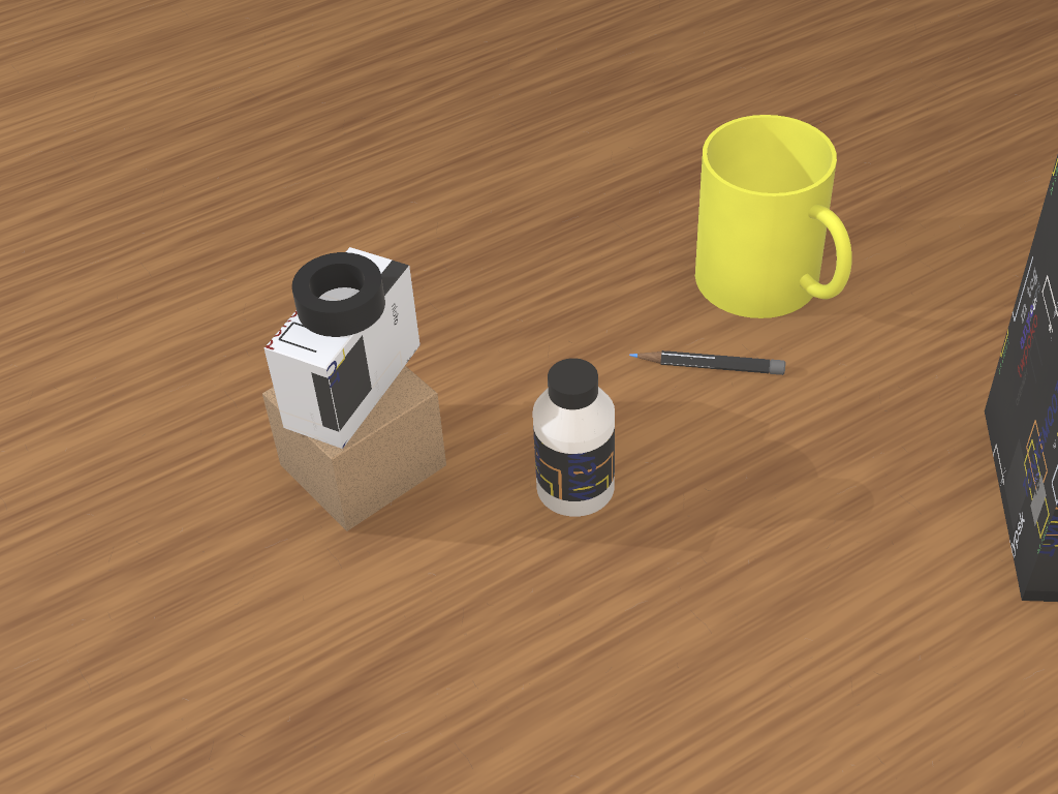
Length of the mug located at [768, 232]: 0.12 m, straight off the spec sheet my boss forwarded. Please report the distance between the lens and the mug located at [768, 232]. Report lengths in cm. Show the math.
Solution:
Real size = 12.0 cm (from the question)
Opposite edges: (773, 115), (773, 316)
Size in the image = 316 - 115 = 201 px
Focal length: about 1420 px
Distance from the camera = focal length * real size / size in the image = 1420 * 12.0 / 201 = 84.8 cm
